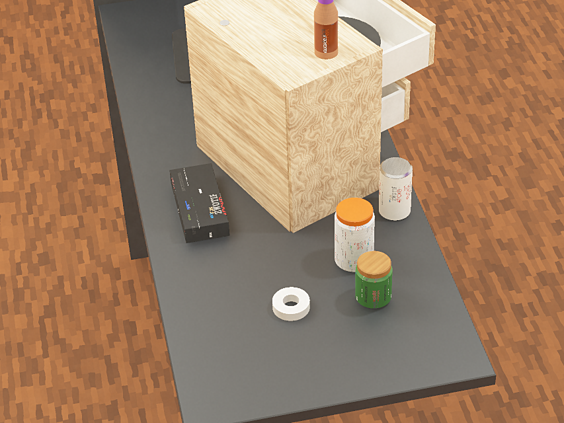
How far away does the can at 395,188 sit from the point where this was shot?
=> Approx. 2.72 m.
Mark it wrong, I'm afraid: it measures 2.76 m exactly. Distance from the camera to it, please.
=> 2.76 m.
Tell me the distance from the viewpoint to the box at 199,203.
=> Approx. 2.82 m.
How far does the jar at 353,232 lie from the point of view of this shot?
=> Approx. 2.63 m.
